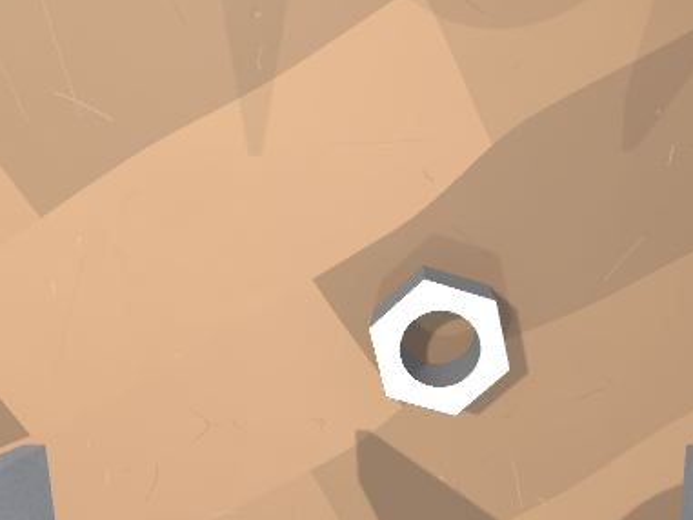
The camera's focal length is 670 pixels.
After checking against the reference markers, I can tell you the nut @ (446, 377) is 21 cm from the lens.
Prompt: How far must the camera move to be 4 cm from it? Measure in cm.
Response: 17 cm

